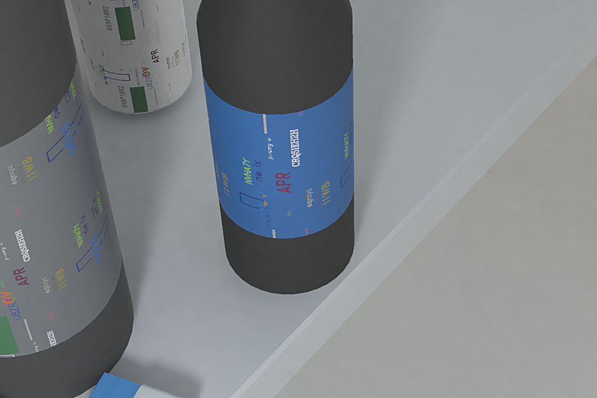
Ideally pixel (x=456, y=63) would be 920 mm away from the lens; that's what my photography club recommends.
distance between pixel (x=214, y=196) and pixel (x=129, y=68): 75 mm.
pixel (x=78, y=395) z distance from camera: 556 mm.
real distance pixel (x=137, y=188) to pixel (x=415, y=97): 149 mm.
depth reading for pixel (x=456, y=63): 680 mm.
